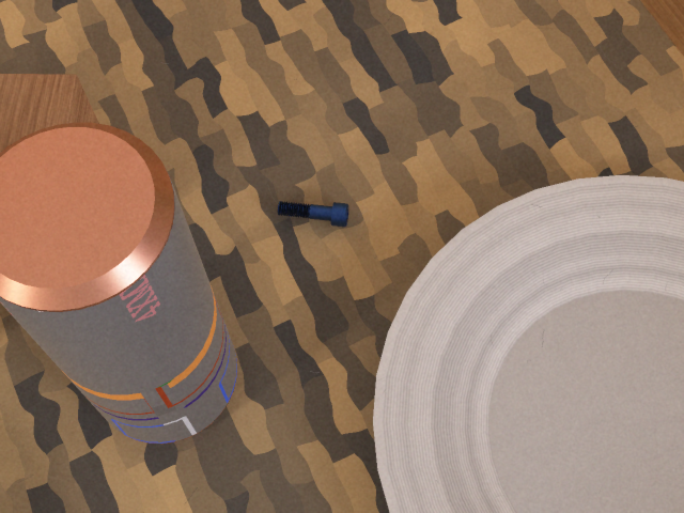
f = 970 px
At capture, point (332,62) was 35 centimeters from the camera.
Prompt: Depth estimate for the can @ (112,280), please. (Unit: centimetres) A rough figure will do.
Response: 19 centimeters

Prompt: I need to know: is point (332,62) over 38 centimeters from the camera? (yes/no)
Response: No

